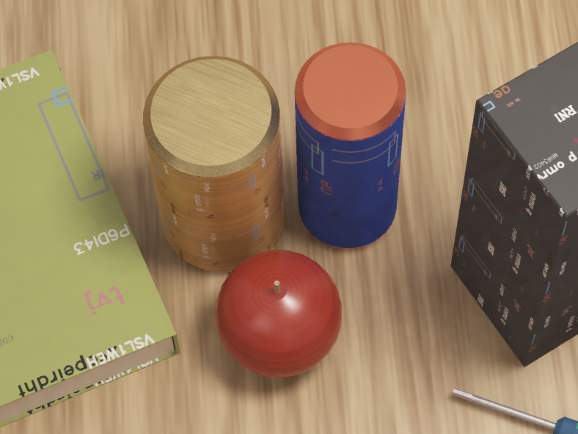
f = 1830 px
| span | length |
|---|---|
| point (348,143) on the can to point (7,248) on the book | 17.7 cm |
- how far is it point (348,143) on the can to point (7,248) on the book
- 17.7 cm
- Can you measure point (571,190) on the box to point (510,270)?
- roughly 9.4 cm
